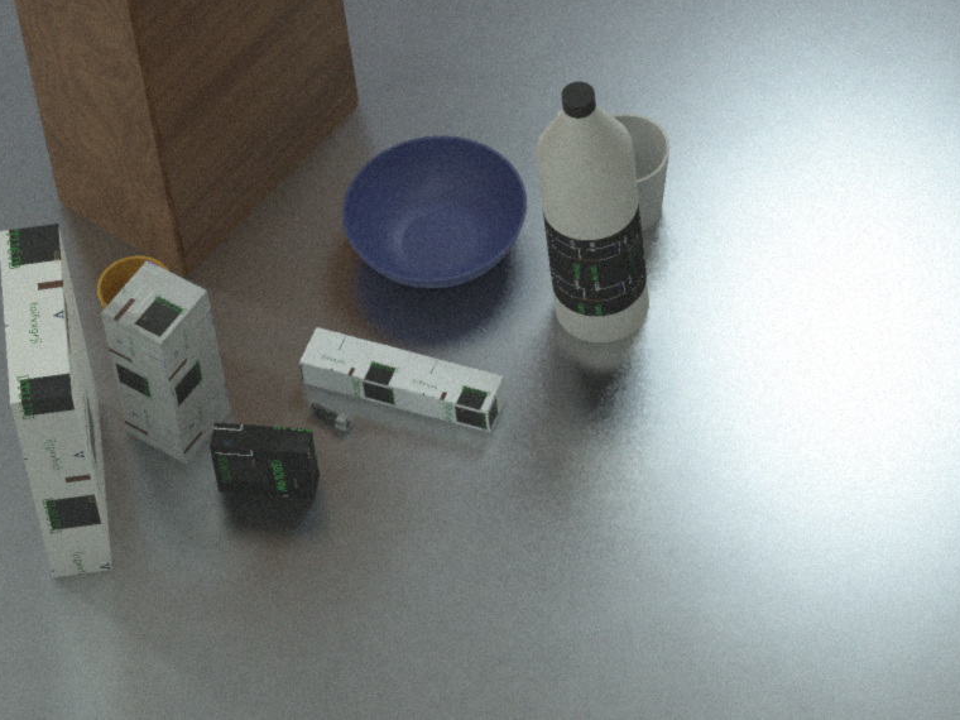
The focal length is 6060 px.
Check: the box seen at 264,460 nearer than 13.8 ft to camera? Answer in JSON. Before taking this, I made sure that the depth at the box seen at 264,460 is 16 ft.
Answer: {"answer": false}
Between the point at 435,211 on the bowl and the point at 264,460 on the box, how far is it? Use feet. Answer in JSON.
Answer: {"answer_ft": 1}
